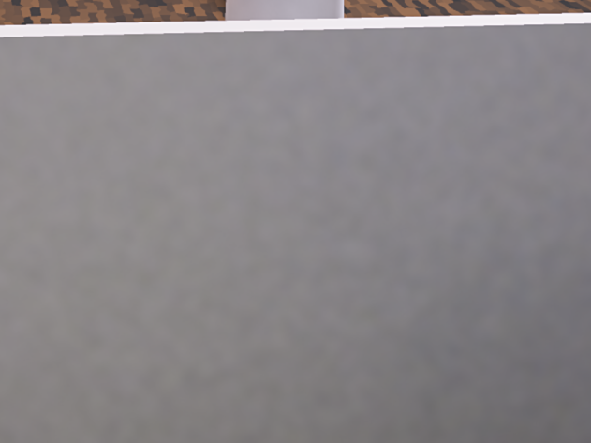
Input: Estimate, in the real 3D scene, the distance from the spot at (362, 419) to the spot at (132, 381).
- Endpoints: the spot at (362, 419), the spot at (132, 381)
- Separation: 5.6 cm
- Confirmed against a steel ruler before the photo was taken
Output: 5.6 cm.
